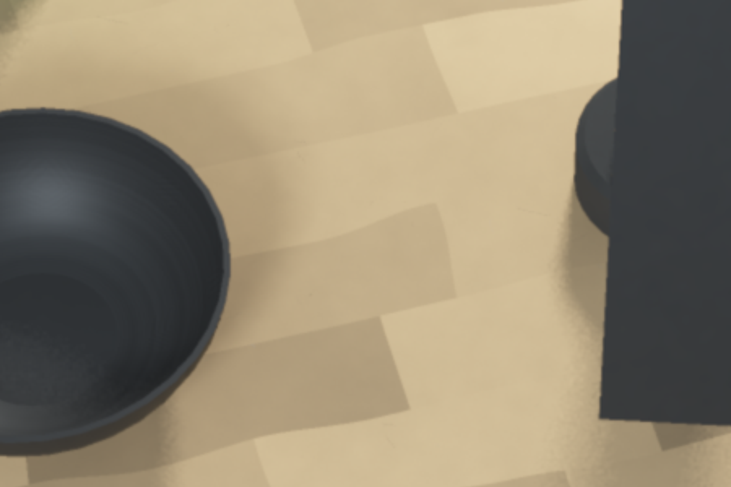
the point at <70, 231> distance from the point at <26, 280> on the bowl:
0.03 m.
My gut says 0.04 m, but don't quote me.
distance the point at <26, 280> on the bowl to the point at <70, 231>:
0.03 m.
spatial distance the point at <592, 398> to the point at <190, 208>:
0.19 m.
